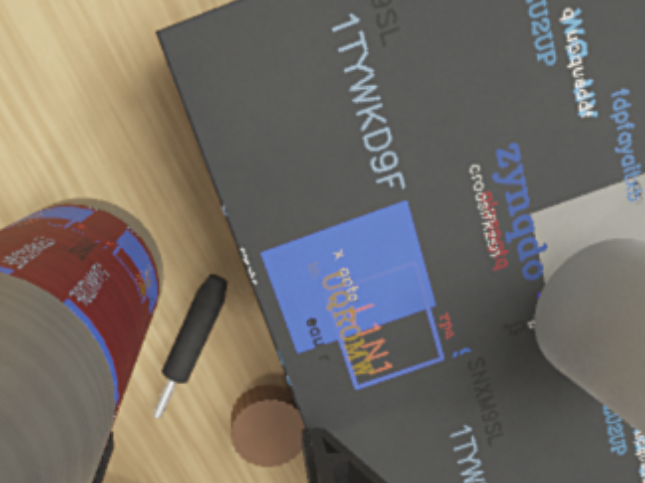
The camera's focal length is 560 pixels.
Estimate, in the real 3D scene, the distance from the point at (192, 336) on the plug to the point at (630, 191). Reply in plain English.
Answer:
About 13.8 cm.
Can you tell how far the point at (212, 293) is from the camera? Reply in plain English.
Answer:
Looks like 18.9 cm.
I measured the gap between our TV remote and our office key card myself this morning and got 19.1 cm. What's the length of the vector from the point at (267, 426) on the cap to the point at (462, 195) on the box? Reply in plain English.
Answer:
Around 10.6 cm.
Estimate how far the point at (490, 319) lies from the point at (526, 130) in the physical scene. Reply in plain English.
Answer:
Roughly 5.3 cm in a straight line.
